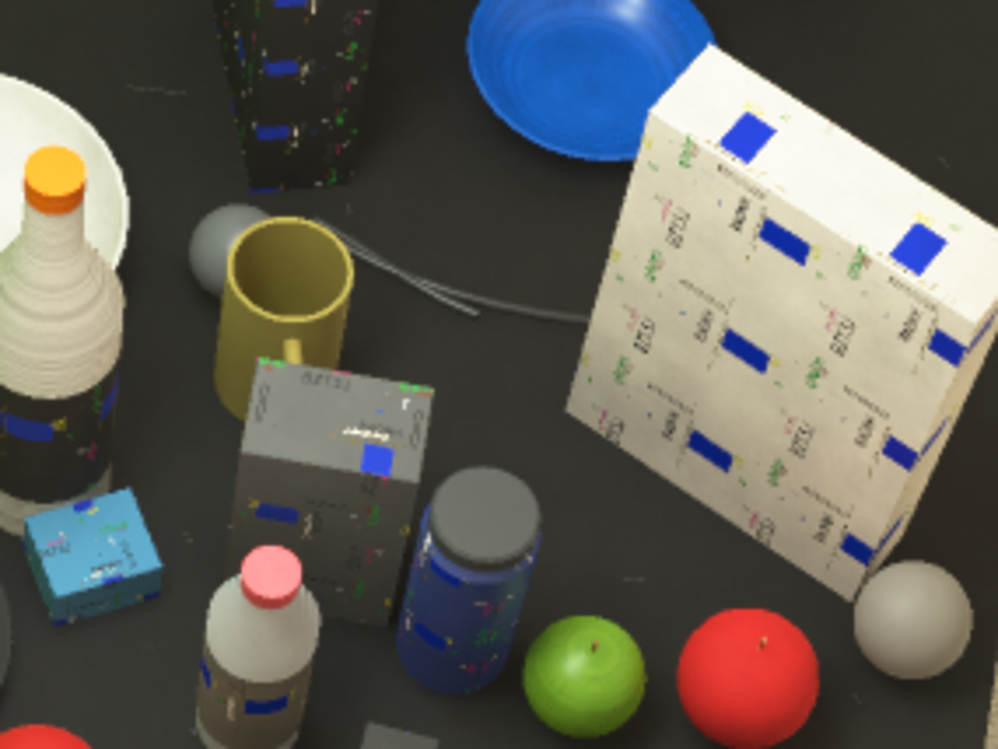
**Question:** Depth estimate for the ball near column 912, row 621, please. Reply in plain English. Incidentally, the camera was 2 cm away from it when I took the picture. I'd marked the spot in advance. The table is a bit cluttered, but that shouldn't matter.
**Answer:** 2 cm can't be right. It looks like about 1.97 m.

